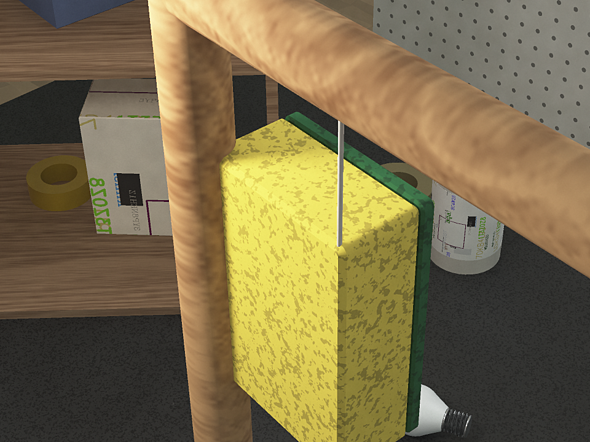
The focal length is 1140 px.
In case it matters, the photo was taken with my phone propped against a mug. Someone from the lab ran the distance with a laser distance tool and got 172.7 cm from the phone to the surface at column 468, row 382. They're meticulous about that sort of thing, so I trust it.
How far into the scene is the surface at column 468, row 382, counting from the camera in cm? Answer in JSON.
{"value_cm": 172.7}
